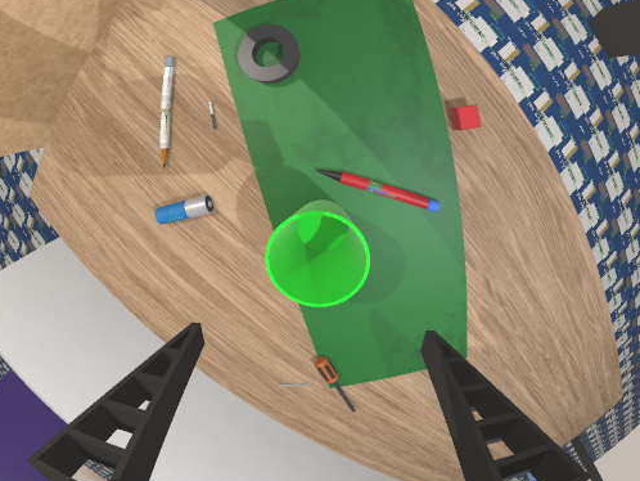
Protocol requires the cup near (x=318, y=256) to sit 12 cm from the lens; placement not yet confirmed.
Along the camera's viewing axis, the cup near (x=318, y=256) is 33 cm out.
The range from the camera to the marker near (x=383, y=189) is 30 cm.
